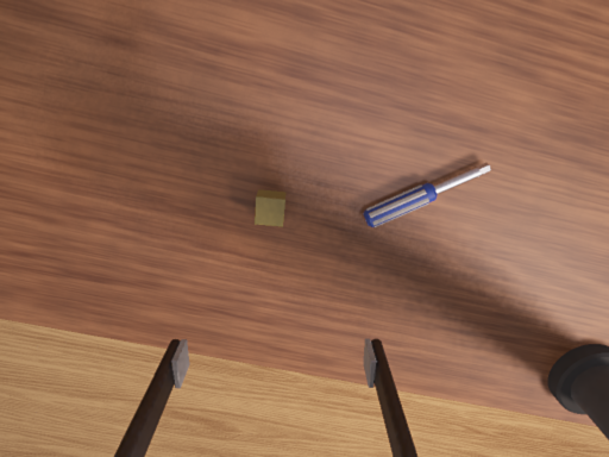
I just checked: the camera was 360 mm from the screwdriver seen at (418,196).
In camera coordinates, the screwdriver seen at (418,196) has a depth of 360 mm.
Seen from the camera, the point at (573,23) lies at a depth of 330 mm.
